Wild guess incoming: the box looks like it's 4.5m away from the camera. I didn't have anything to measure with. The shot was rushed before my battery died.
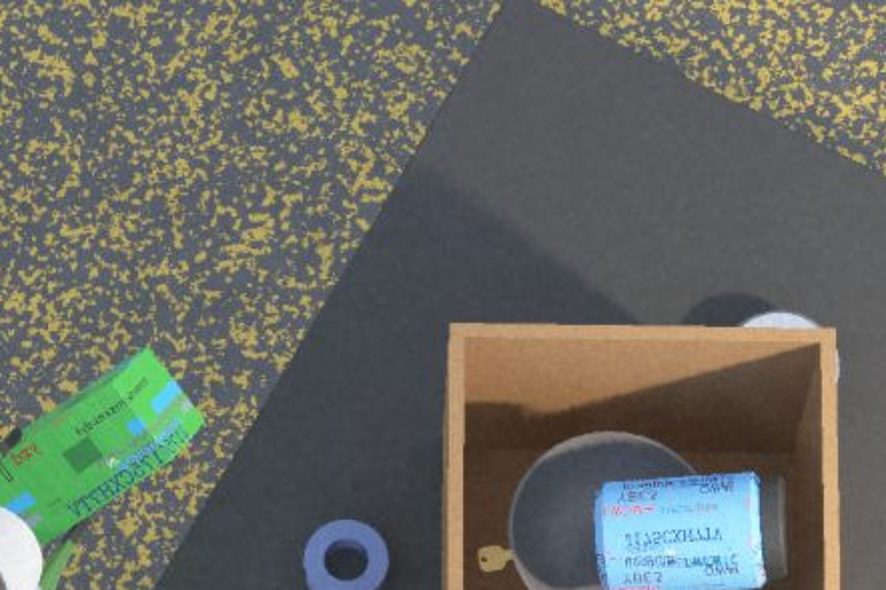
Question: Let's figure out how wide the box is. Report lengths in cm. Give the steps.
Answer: Depth ~ 335.6 cm
Opposite edges: (53, 411), (113, 498)
Span in pixels = sqrt((113 - 53)**2 + (498 - 411)**2) = 106 px
Focal length ~ 4990 px
True span = depth * span in pixels / focal length = 335.6 * 106 / 4990 = 7.1 cm
